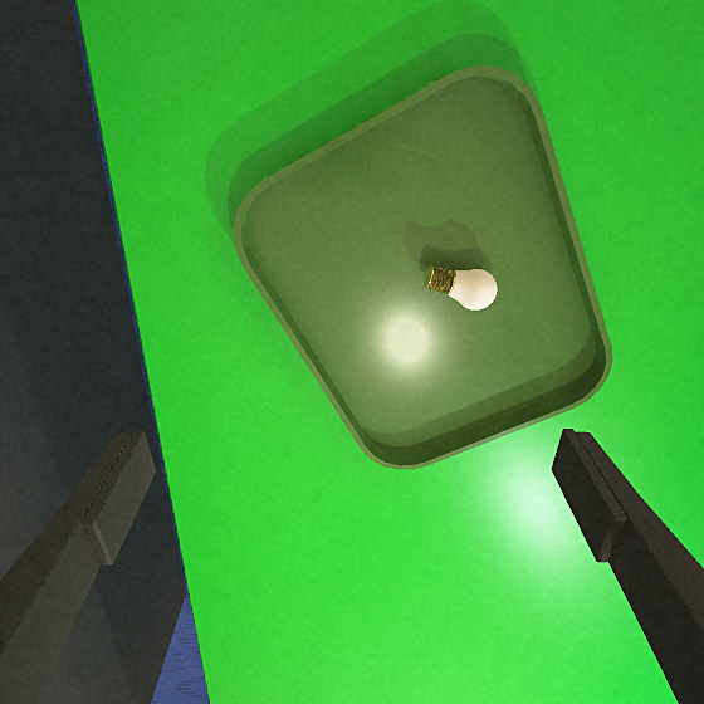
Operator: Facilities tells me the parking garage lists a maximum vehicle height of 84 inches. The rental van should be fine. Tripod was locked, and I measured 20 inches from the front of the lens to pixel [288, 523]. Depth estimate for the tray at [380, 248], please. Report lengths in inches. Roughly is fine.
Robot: The range from the camera to the tray at [380, 248] is 14 inches.
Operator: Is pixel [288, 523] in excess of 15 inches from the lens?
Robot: yes
